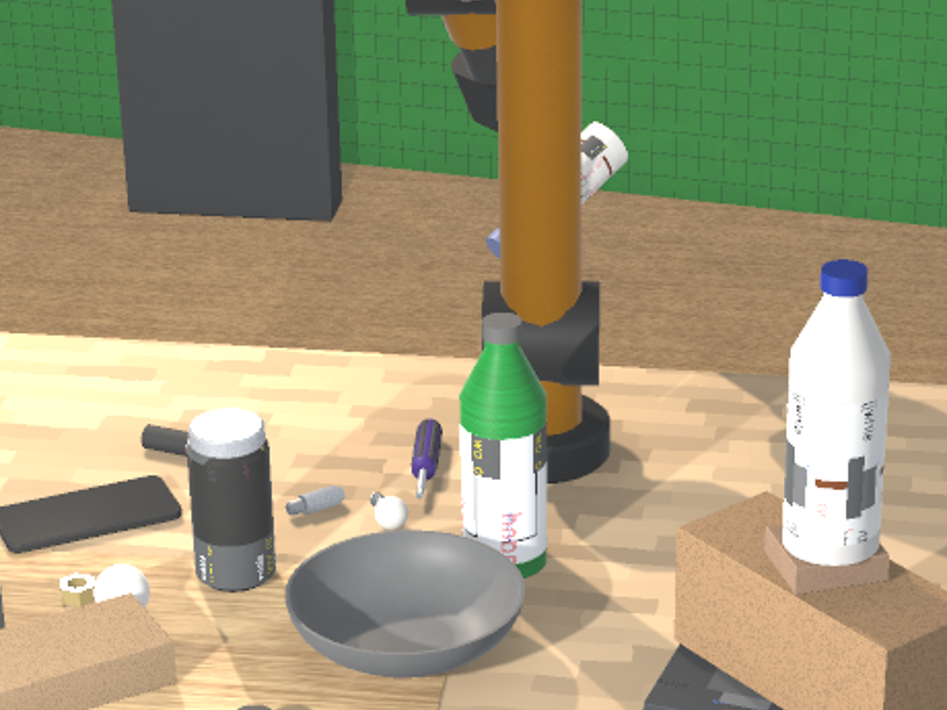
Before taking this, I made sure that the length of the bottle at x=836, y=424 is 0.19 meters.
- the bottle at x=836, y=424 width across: 0.06 meters
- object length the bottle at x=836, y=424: 0.19 meters
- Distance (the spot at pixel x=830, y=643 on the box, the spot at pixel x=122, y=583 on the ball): 0.52 meters
